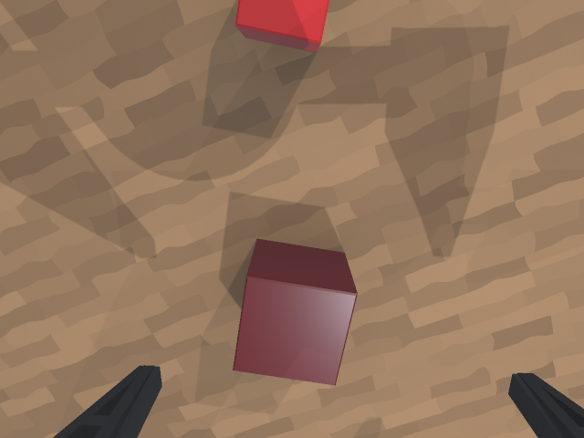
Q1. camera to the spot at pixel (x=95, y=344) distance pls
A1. Maybe 17.8 cm.

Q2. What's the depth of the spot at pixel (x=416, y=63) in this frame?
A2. Its depth is about 14.2 cm.

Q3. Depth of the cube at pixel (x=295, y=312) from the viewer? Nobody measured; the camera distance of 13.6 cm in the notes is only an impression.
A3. I'd say 13 cm.

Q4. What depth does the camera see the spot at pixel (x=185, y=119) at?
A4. Around 14.8 cm.

